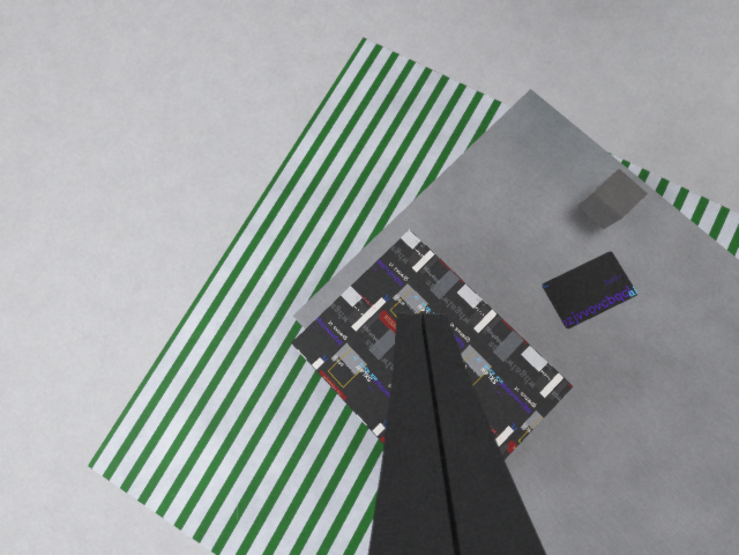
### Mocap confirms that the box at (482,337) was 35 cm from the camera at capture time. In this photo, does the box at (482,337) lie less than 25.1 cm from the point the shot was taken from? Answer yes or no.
no

